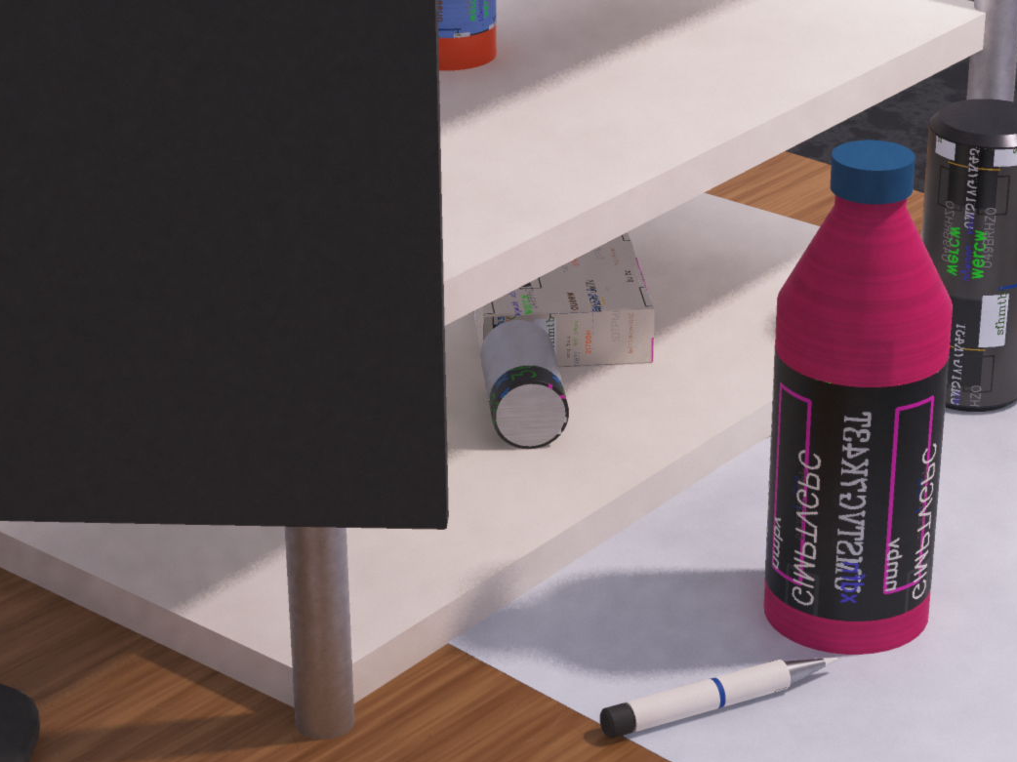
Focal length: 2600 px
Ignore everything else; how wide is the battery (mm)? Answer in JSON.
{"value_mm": 32}
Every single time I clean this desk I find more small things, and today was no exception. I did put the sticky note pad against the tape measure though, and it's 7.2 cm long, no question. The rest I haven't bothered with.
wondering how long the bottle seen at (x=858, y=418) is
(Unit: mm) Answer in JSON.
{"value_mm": 198}
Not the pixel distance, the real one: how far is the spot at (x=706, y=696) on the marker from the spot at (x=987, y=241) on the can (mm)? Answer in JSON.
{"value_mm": 288}
